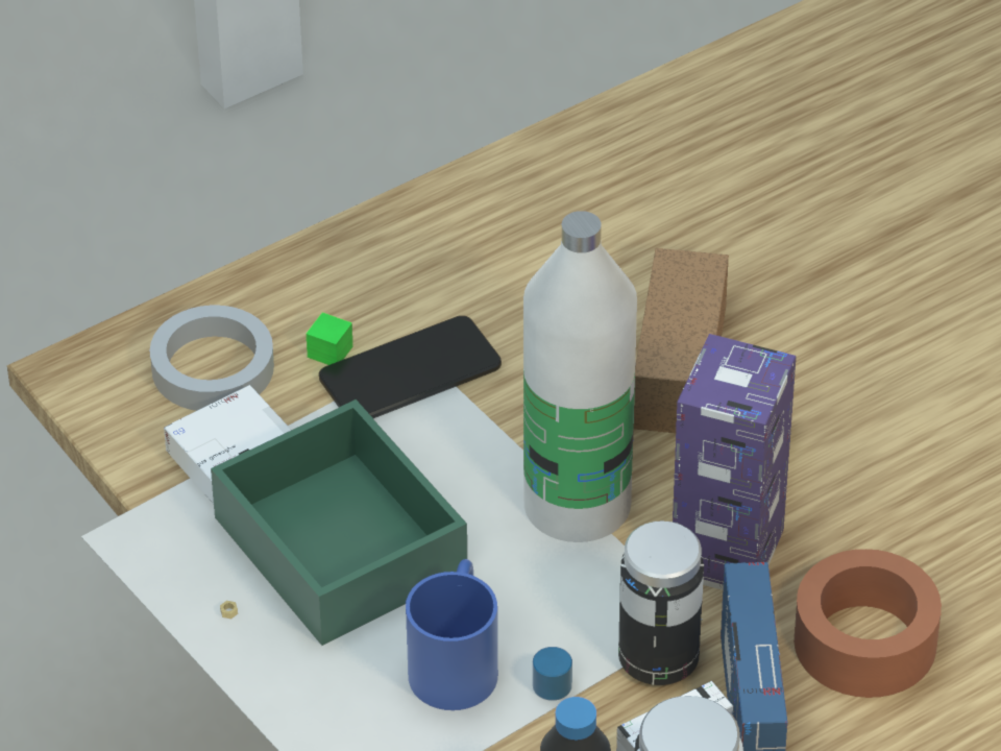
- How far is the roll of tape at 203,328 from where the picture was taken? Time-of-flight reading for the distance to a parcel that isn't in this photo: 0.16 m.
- approximately 3.22 m
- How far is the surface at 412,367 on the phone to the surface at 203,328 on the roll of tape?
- approximately 0.18 m
